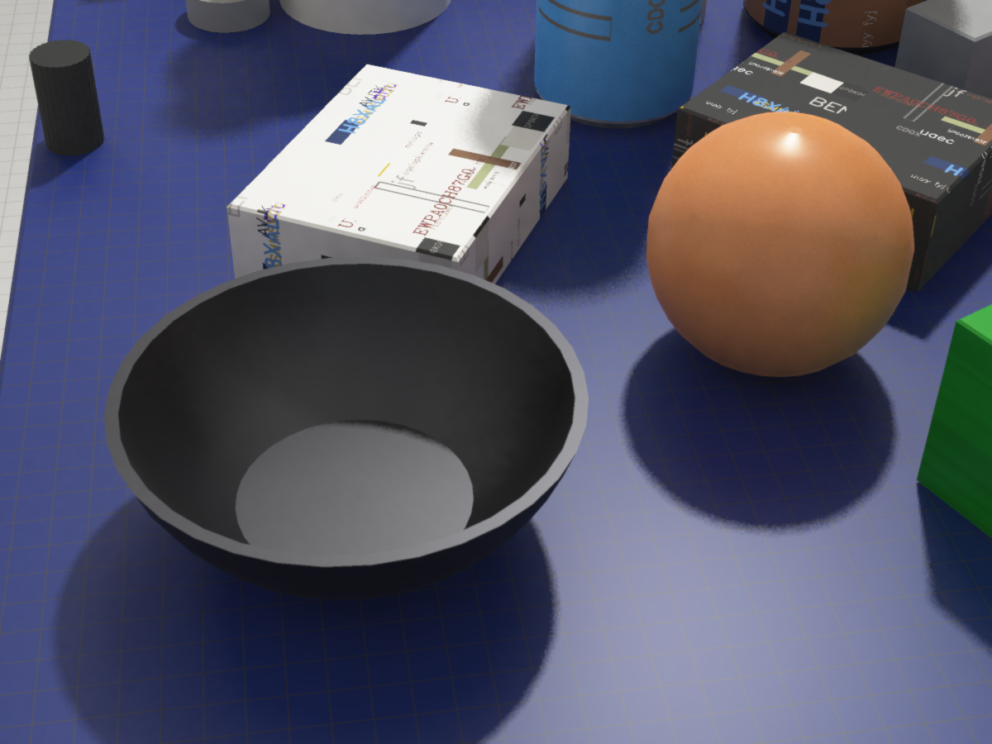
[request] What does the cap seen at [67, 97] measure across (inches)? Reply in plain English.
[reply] 0.7 in or so.
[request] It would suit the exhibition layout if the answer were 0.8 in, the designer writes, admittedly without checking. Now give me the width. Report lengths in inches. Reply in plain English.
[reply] Roughly 0.7 in.
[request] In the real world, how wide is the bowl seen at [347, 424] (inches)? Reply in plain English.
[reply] Approximately 4.1 in.
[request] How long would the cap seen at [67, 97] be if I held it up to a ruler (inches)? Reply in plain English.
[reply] Around 1.4 in long.
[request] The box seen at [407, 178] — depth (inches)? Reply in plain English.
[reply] Estimated at 17 in.
